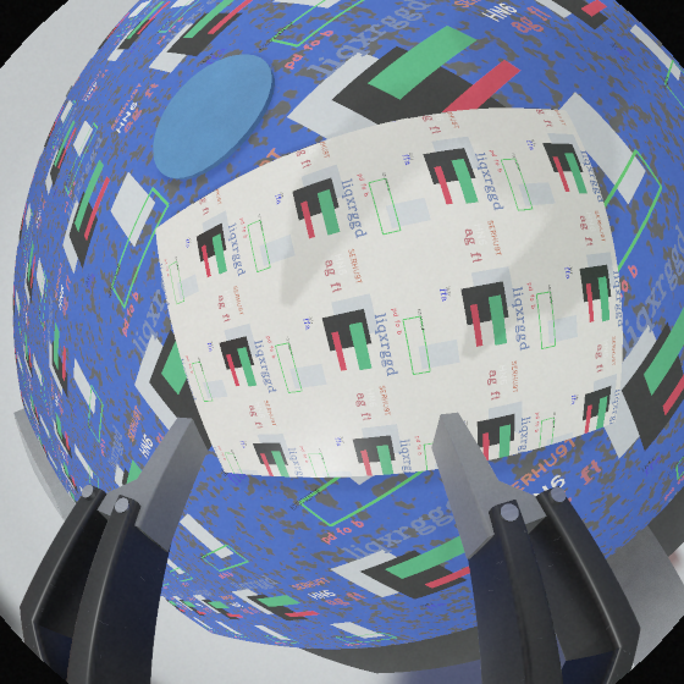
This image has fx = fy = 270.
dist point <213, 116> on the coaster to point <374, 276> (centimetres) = 14.3
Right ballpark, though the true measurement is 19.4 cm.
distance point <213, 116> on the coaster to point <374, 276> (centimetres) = 19.4
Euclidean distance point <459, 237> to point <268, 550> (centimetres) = 35.3
